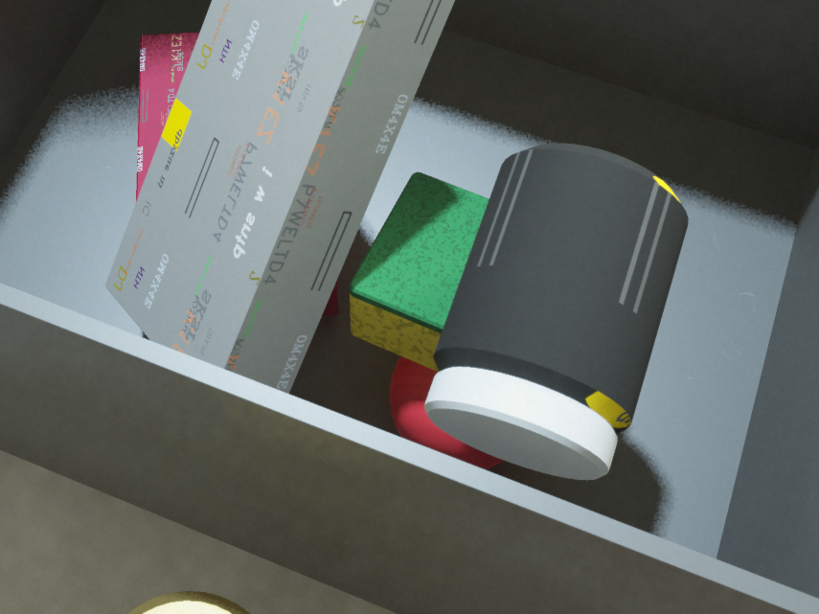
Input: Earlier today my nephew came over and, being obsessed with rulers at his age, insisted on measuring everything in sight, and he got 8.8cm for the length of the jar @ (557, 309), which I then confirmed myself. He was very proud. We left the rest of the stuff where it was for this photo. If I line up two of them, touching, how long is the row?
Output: It works out to 17.6cm.
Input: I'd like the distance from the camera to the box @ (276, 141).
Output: Depth: 35.4cm.
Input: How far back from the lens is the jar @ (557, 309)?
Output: 31.4cm from the camera.
